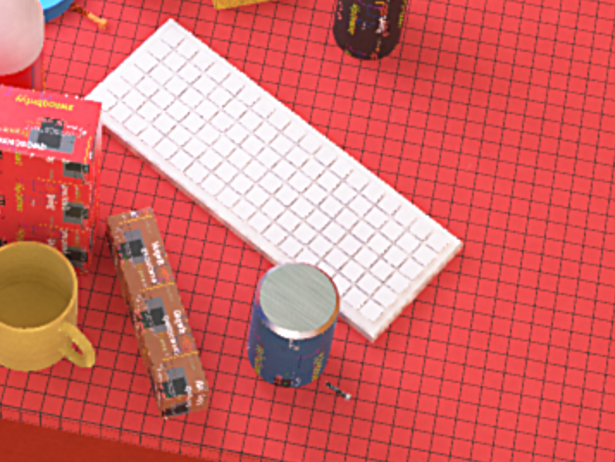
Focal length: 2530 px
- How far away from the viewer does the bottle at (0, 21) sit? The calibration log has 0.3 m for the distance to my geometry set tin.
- 2.16 m
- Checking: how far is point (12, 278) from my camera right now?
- 2.27 m
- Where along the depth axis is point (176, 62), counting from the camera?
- 2.39 m
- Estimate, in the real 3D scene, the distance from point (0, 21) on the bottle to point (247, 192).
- 0.31 m
